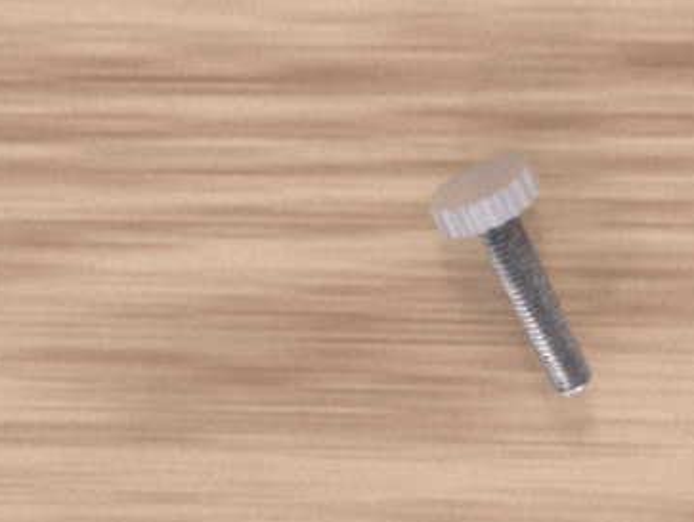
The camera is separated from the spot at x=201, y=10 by 16.3 cm.
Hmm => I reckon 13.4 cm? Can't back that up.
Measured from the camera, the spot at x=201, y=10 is 16.3 cm away.
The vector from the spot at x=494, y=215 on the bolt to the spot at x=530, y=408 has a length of 4 cm.
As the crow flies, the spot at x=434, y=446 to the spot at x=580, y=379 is 2.9 cm.
